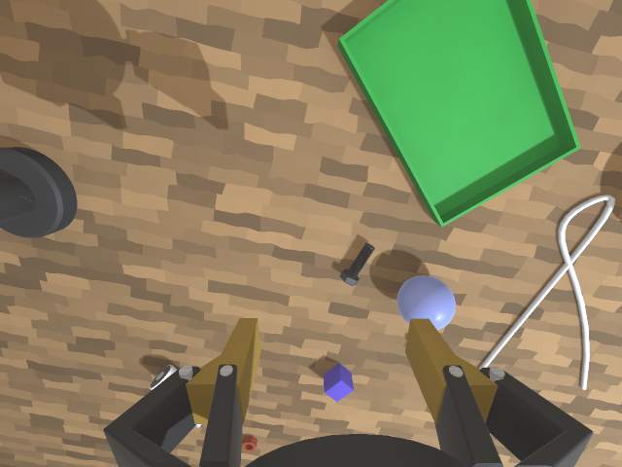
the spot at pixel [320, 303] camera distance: 323 mm
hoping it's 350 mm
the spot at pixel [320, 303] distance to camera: 323 mm
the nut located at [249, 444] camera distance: 394 mm
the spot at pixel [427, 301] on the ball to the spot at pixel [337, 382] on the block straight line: 155 mm
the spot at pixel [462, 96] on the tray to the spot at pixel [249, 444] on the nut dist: 505 mm
